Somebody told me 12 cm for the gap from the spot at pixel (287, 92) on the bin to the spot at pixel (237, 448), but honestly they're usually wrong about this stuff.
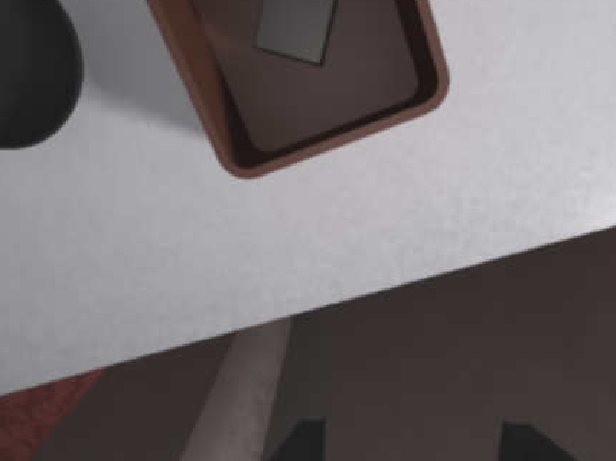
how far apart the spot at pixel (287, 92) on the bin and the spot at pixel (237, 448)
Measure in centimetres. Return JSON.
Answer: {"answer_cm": 39.3}
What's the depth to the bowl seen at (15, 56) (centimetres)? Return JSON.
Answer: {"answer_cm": 36.6}
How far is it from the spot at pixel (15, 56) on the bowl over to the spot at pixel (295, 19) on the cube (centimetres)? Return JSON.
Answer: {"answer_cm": 23.1}
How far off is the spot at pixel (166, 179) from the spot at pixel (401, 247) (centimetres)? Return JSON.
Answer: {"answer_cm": 21.1}
